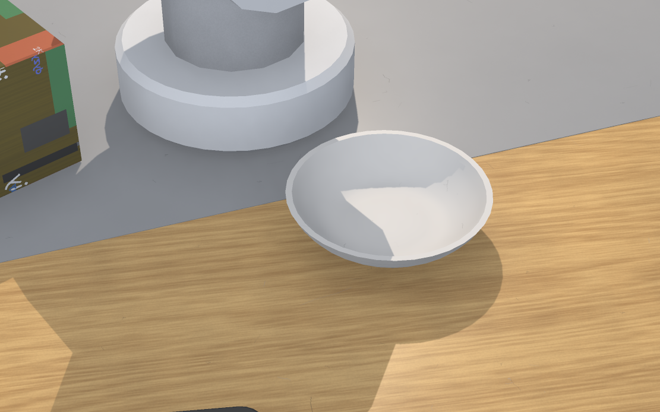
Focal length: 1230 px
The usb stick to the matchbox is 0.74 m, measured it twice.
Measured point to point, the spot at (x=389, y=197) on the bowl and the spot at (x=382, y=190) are 0.007 m apart.
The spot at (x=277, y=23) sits 0.624 m from the camera.
